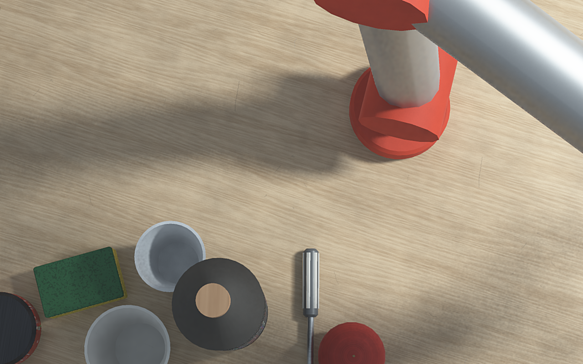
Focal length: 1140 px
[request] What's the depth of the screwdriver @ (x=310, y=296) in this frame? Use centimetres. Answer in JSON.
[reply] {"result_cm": 130}
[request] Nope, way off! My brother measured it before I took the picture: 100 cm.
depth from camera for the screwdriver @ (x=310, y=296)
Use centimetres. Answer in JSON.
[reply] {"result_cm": 100}
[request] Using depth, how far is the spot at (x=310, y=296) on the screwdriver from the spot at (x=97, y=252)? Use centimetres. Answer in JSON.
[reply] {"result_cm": 19}
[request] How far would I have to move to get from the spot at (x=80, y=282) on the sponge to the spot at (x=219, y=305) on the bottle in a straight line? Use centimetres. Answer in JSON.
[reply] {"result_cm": 25}
